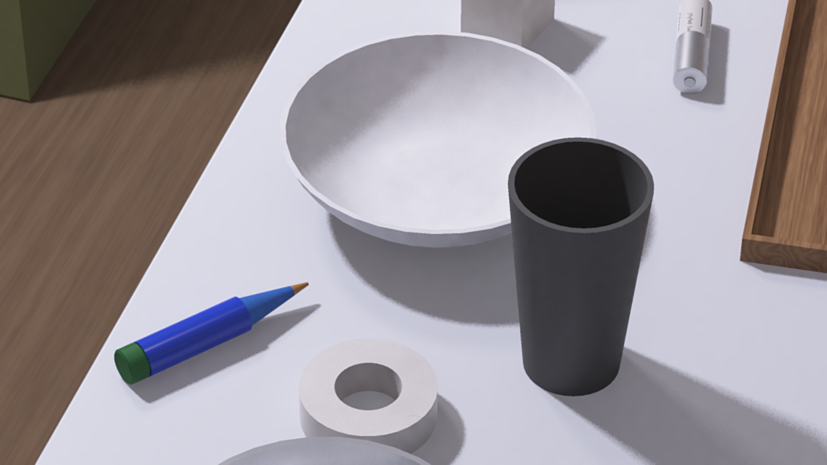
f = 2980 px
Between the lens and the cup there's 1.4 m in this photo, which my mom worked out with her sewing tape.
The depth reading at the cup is 1.4 m.
